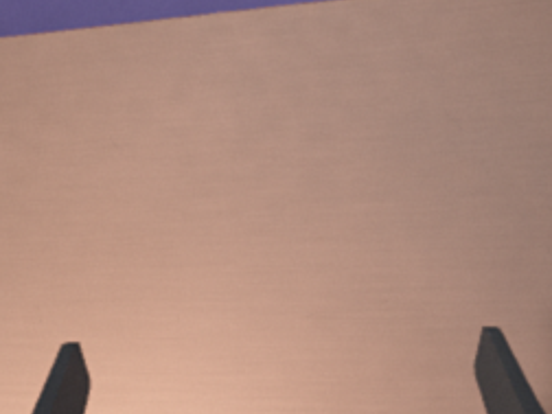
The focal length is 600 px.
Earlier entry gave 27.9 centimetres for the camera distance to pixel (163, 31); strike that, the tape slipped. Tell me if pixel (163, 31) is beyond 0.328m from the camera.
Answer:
No
